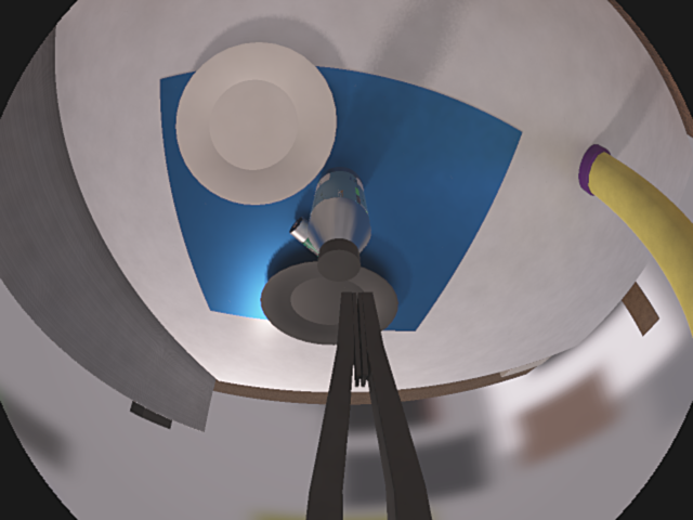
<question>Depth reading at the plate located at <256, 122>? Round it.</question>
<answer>8 inches.</answer>
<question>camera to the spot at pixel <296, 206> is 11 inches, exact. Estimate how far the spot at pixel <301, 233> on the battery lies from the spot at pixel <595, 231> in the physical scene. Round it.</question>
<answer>24 inches.</answer>
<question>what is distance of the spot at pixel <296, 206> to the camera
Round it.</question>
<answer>11 inches.</answer>
